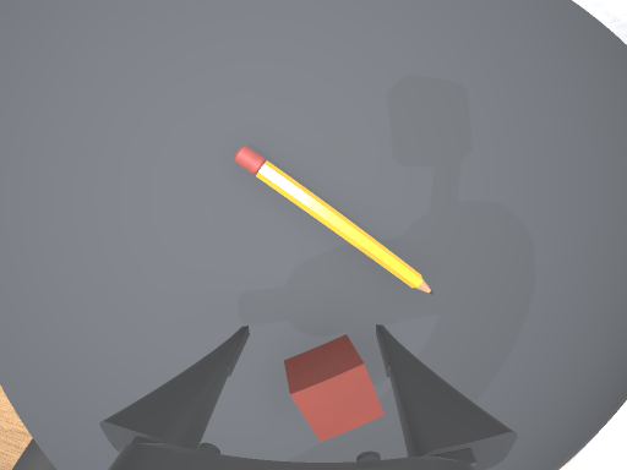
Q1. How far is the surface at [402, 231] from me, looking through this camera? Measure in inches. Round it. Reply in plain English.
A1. I'd estimate 6 inches.

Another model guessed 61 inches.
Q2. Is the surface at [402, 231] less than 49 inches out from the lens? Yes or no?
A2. yes

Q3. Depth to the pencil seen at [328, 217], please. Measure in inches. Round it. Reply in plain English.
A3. It's roughly 5 inches from the lens.

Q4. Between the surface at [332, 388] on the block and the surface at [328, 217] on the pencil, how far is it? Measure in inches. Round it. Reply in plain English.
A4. Around 3 inches, point to point.

